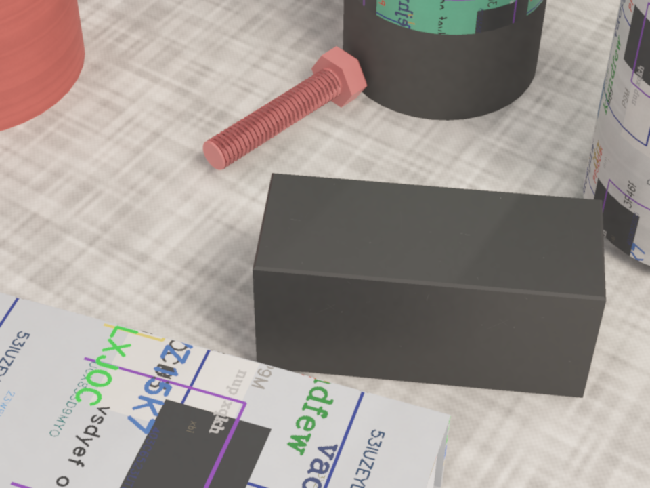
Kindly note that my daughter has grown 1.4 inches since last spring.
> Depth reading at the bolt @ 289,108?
Estimated at 19.3 inches.
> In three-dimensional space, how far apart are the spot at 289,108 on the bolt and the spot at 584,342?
About 5.9 inches, straight-line.
